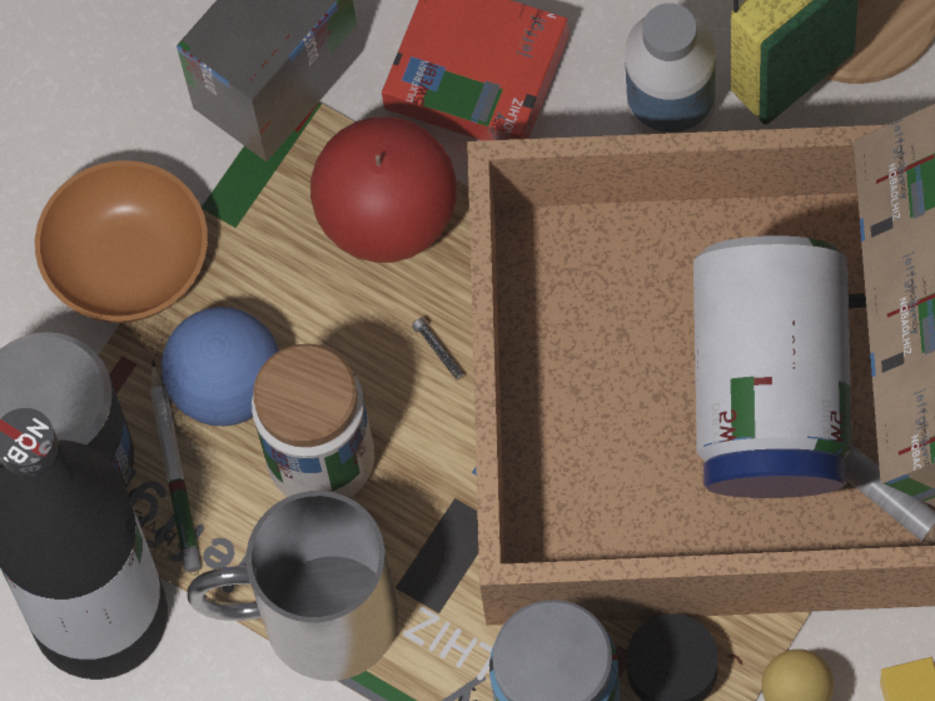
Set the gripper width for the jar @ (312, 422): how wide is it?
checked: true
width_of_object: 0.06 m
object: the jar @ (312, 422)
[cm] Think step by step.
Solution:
Physical span = 6.0 cm (from the question)
No estimate is needed, so the answer is 6.0 cm.
